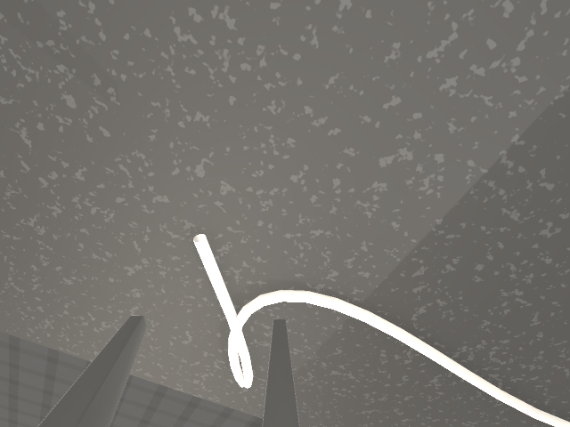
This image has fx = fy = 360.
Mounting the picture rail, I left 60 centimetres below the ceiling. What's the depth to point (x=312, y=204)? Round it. 15 centimetres
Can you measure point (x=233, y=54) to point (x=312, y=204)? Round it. 6 centimetres
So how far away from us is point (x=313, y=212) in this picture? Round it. 15 centimetres
